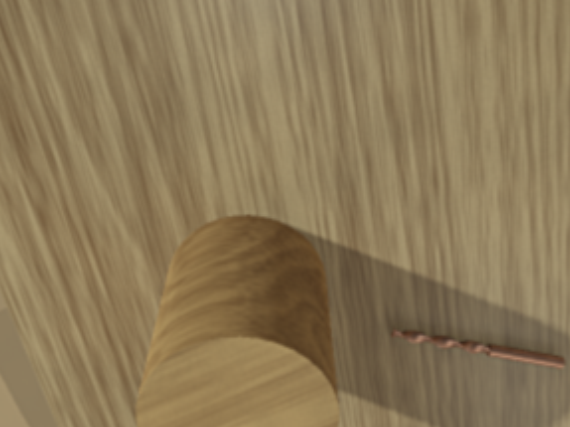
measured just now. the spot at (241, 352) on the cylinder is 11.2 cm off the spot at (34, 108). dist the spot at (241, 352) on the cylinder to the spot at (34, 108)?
11.2 cm

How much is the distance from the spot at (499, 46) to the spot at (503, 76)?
1 cm

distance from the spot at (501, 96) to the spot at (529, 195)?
4 cm

